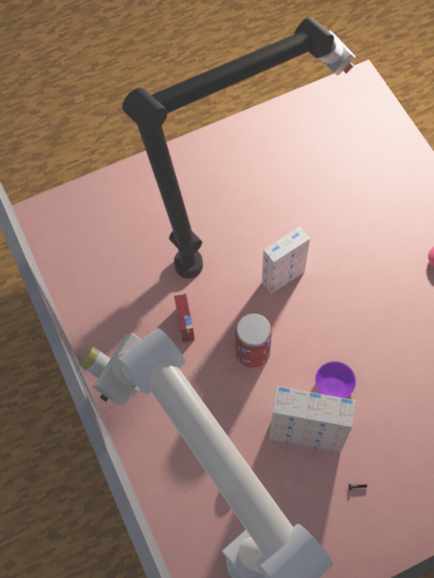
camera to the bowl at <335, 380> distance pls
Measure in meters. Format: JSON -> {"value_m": 1.88}
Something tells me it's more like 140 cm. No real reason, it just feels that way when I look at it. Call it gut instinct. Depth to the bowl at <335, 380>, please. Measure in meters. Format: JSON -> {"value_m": 1.88}
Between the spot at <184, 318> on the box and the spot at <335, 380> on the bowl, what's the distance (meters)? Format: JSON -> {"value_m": 0.37}
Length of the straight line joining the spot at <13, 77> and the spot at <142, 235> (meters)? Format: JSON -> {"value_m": 1.29}
